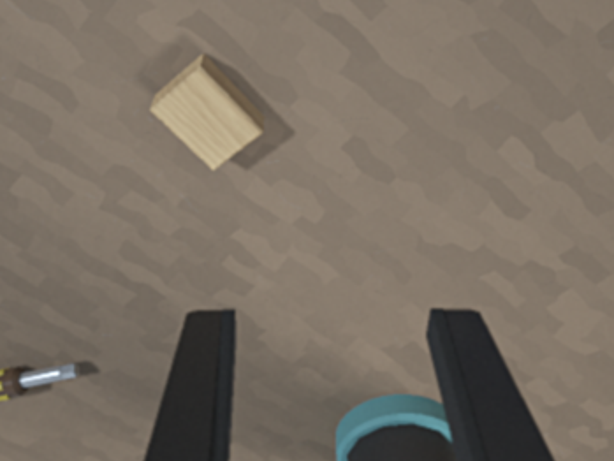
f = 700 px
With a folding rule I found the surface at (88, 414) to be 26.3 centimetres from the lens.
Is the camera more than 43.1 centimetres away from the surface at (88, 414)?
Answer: no
